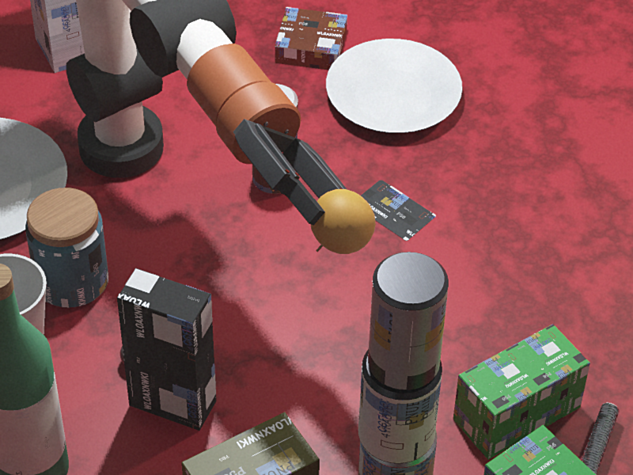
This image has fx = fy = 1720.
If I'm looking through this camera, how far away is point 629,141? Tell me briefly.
Looks like 2.09 meters.
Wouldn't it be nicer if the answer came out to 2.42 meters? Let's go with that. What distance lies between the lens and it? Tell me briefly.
Looks like 2.09 meters.
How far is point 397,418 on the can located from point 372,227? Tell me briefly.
Estimated: 0.18 meters.
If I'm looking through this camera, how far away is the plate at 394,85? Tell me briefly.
Close to 2.14 meters.
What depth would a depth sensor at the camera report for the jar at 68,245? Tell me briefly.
1.82 meters or so.
